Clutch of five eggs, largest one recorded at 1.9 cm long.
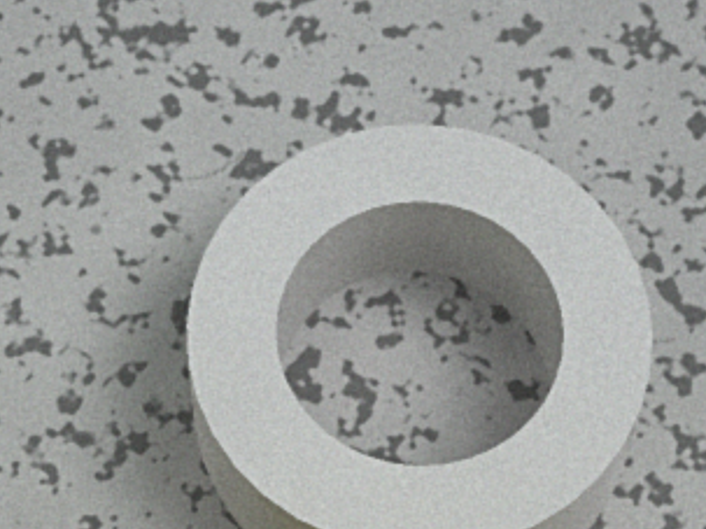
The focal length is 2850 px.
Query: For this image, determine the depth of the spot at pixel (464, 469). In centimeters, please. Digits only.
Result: 30.9
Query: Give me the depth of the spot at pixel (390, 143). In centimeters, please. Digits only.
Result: 32.6
